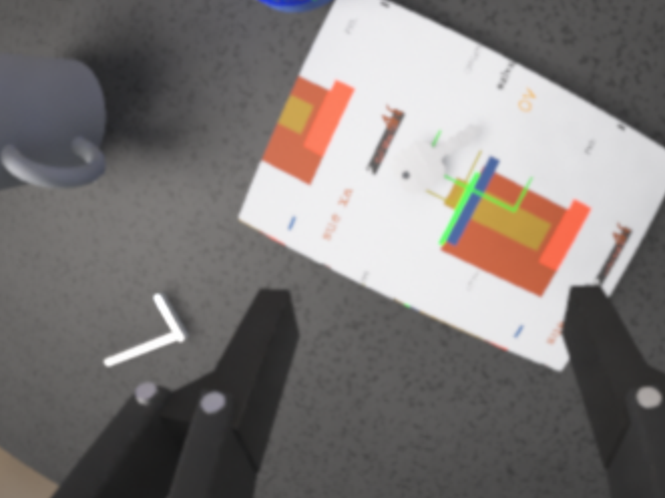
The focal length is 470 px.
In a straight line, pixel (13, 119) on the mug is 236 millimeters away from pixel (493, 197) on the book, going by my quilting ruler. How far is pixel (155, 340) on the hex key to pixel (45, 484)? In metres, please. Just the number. 0.47
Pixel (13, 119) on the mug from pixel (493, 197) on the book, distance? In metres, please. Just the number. 0.236
